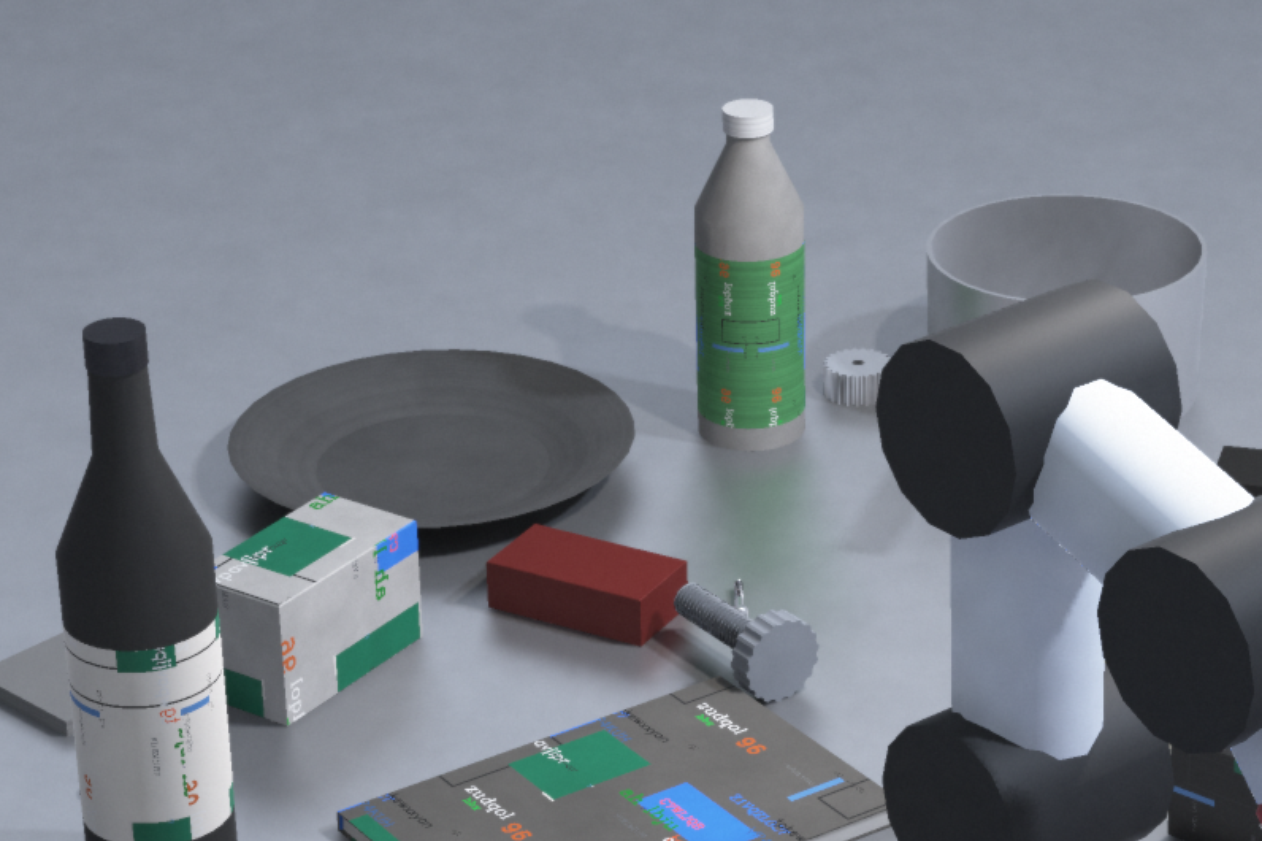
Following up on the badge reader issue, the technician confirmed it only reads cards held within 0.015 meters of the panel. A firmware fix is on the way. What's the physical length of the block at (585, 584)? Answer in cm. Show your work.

Distance ≈ 221.3 cm
Opposite edges: (489, 560), (672, 606)
Span in pixels = √((672 − 489)² + (606 − 560)²) = 189 px
Focal length ≈ 3960 px
True span = distance × span in pixels ÷ focal length = 221.3 × 189 ÷ 3960 = 10.6 cm
